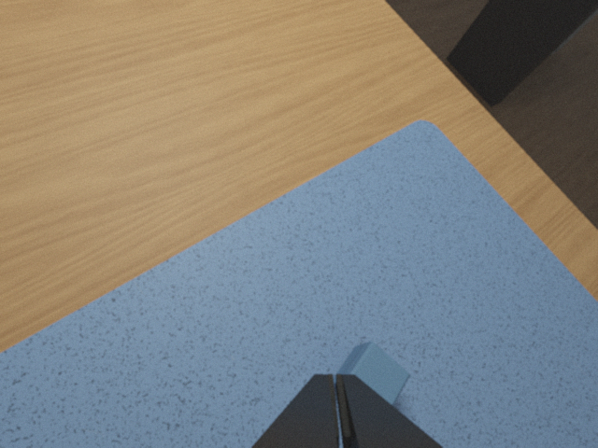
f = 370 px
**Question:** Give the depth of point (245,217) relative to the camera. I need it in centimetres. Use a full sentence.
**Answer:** Seen from the camera, point (245,217) lies at a depth of 25.4 centimetres.

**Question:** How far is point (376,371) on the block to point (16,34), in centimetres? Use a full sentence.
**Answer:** Going straight from point (376,371) on the block to point (16,34) covers 34 centimetres.

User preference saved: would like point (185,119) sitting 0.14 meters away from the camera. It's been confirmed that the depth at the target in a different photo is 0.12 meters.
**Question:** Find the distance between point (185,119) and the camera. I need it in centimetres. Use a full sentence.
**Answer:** Along the camera's viewing axis, point (185,119) is 27.6 centimetres out.

